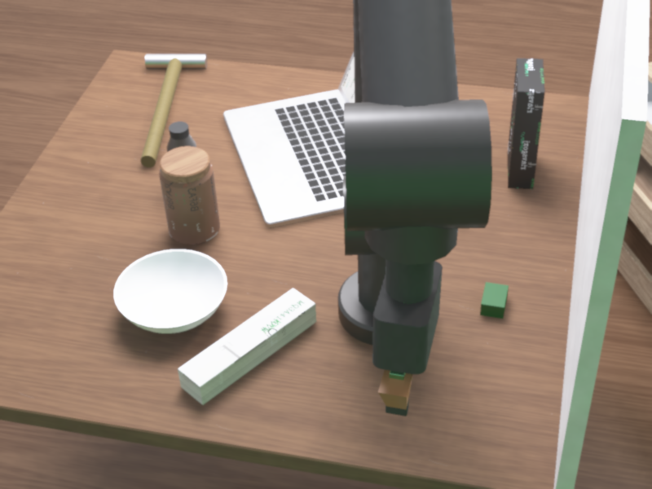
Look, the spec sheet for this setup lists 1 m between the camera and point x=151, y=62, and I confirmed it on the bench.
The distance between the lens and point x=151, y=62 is 1 m.
